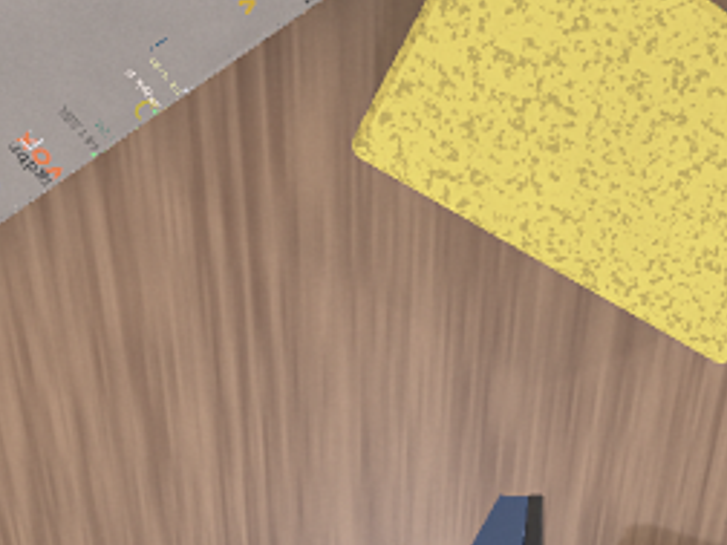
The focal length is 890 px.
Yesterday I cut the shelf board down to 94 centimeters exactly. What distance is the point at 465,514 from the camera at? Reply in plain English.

Maybe 27.5 centimeters.

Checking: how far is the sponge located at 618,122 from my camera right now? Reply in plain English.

Looks like 19.2 centimeters.

